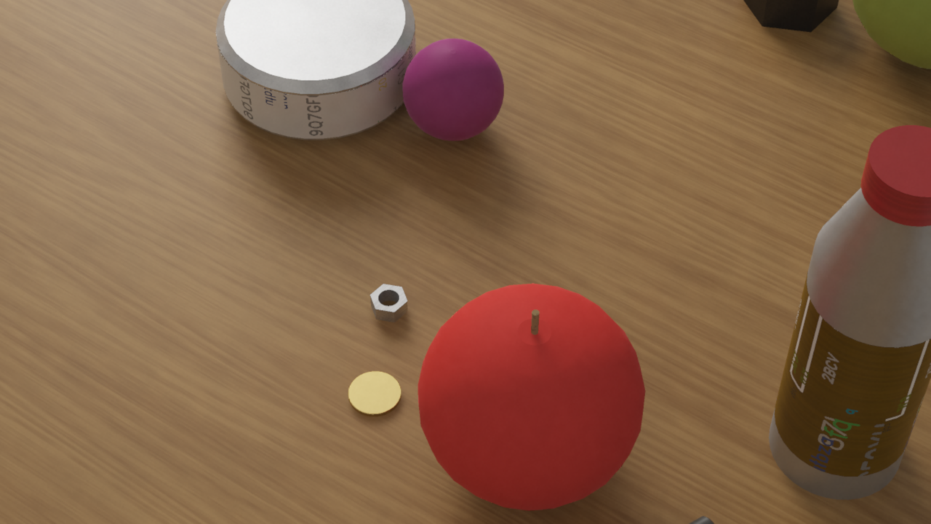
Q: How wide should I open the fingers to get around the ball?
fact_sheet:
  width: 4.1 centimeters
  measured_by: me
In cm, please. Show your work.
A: True size = 4.1 cm, as given
So the width is 4.1 cm.
